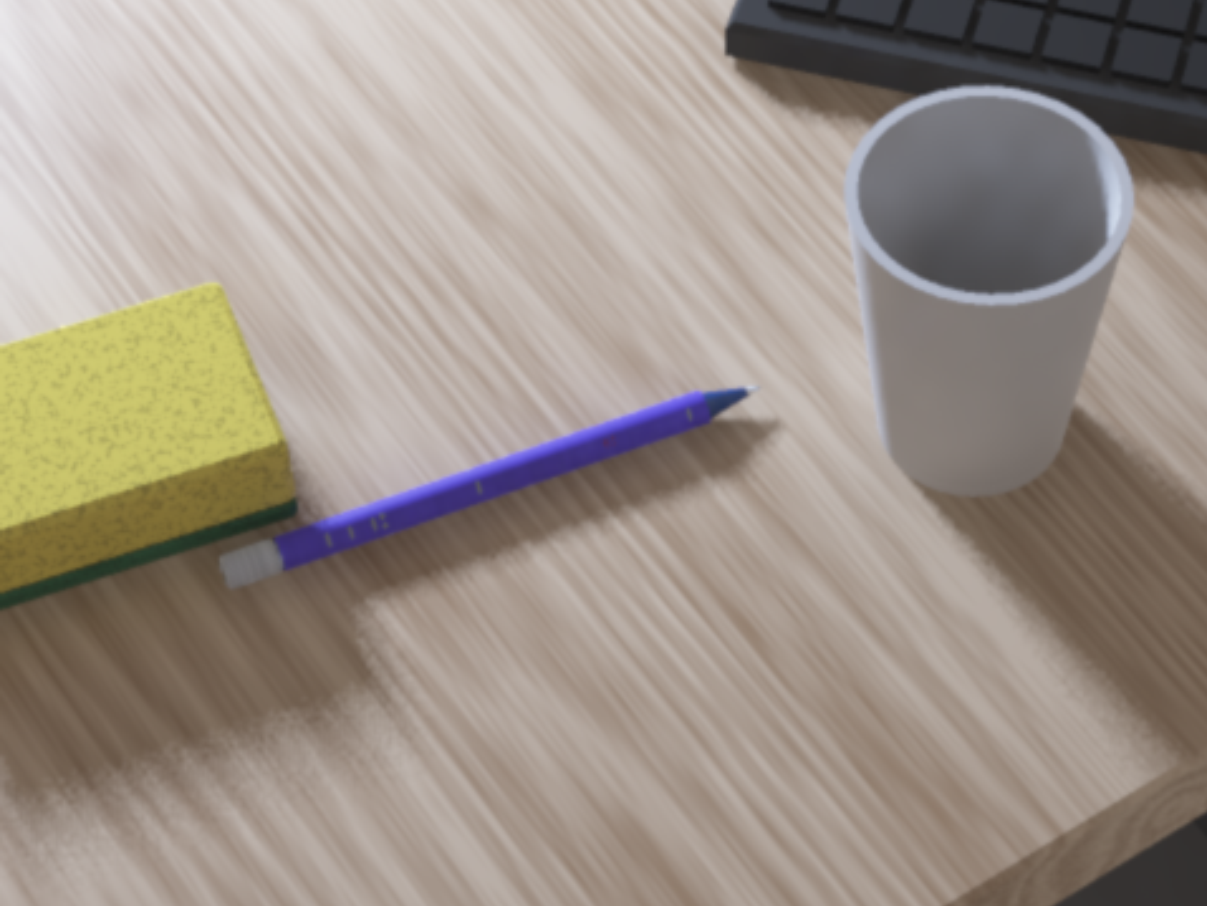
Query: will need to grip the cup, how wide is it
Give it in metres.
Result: 0.062
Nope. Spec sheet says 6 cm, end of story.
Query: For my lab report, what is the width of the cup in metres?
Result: 0.06
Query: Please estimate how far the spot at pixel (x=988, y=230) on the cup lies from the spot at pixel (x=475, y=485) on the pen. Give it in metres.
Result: 0.138
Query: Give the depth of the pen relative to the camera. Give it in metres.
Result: 0.872
